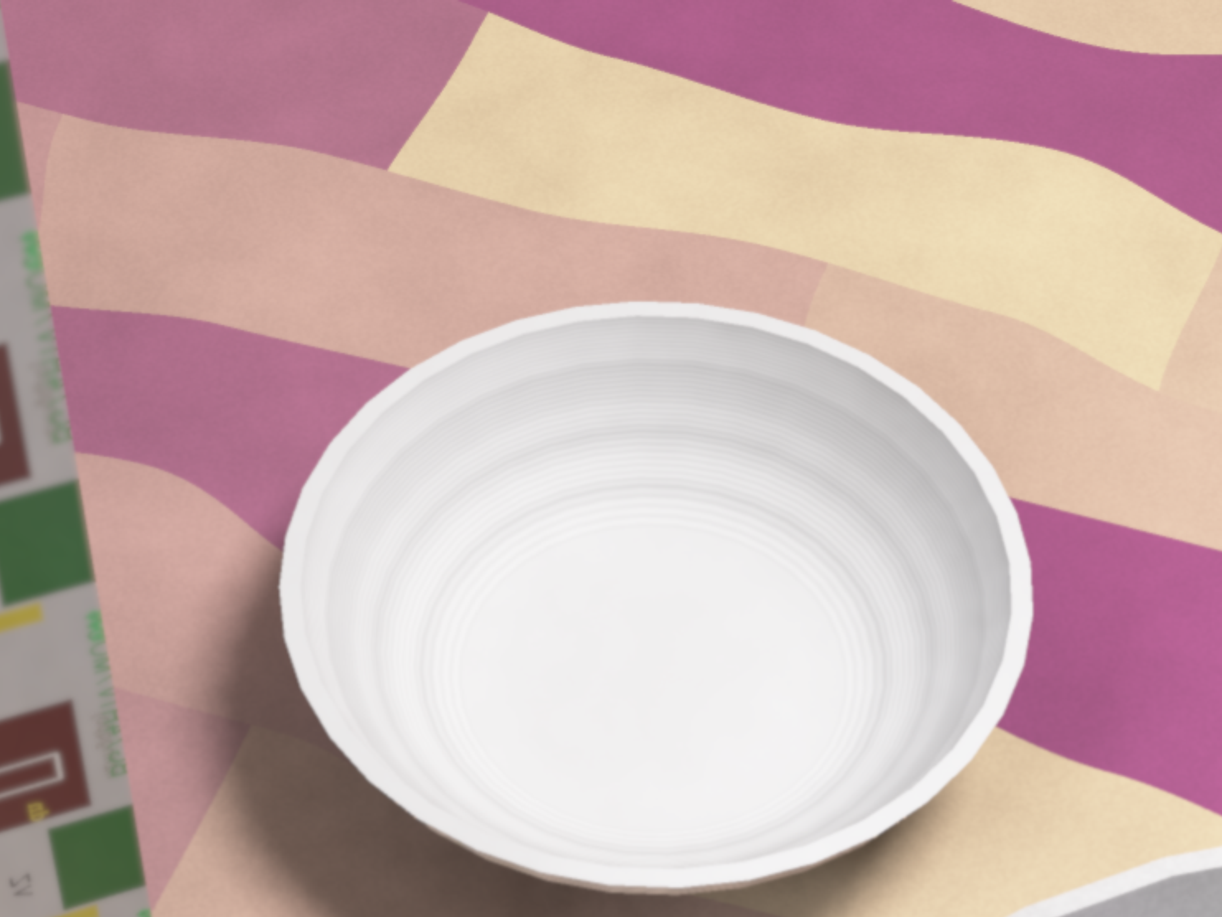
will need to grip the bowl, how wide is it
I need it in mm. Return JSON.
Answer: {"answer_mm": 111}
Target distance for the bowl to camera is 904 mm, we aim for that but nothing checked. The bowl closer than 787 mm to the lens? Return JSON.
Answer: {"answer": true}
